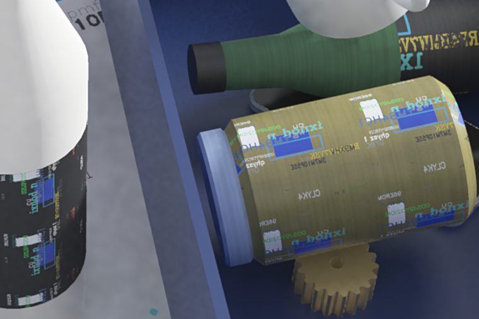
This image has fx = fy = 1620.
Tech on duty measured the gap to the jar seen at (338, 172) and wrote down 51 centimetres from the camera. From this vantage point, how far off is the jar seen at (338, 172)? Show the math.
Depth = 51.0 cm (as stated)
There's nothing to calculate: the depth is 51.0 cm.
